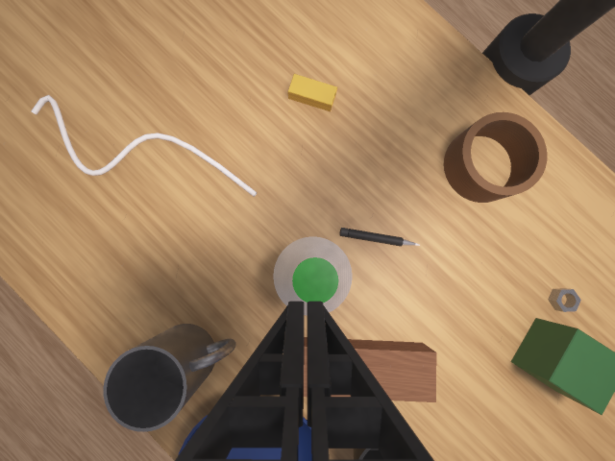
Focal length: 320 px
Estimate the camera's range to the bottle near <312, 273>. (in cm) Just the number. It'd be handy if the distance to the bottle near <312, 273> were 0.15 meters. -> 20.8
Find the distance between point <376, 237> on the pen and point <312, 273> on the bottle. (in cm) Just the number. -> 19.1
